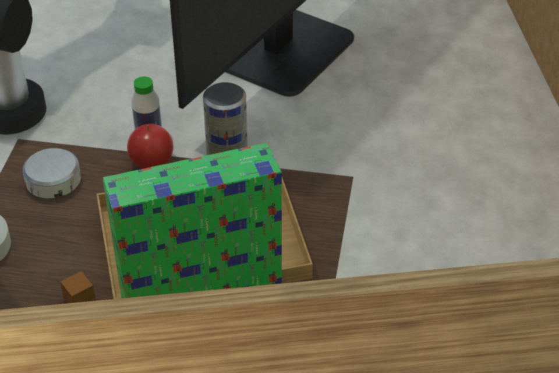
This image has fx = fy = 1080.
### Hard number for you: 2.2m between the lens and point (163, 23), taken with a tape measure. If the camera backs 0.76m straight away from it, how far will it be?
2.96m

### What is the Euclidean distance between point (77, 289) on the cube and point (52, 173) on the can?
0.27m

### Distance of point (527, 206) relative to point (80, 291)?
0.75m

